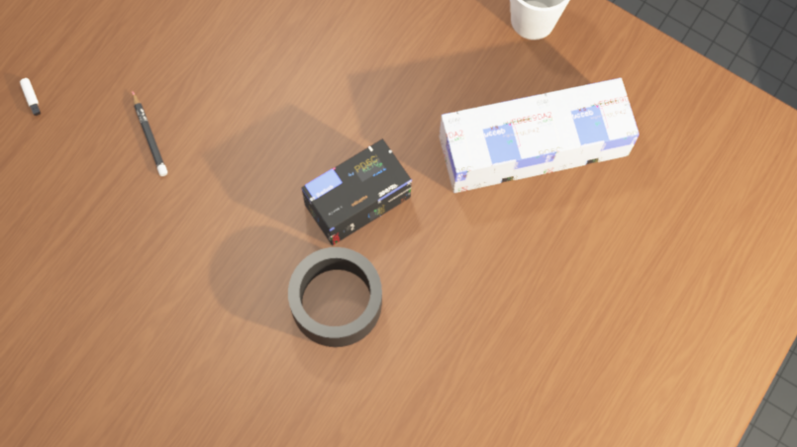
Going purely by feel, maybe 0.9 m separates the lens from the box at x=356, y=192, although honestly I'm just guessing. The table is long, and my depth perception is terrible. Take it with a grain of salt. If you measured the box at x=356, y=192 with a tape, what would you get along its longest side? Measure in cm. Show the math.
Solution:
Depth ≈ 134.3 cm
Edges: (314, 218), (400, 164)
Size in the image = √((400 - 314)² + (218 - 164)²) = 102 px
Focal length ≈ 1230 px
True size = depth · size in the image / focal length = 134.3 · 102 / 1230 = 11.1 cm
